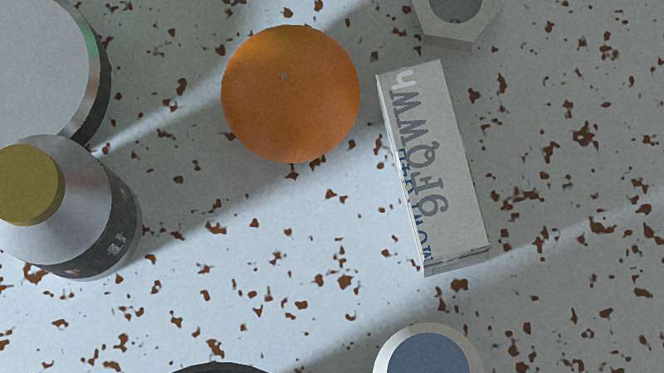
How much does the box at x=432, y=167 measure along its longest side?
92 millimetres

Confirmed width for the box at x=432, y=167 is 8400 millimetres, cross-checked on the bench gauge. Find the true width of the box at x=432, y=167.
I think there's been a mix-up: it looks like 30 millimetres, not 8400 millimetres.

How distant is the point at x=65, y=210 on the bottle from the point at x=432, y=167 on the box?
149 millimetres

